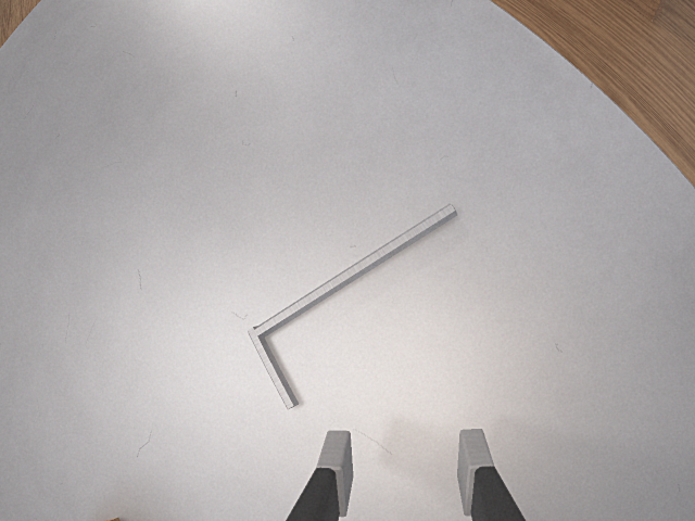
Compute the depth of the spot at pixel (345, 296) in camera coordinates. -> 12.7 centimetres.
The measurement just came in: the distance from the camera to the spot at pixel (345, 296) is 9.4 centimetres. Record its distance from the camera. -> 9.4 centimetres from the camera.
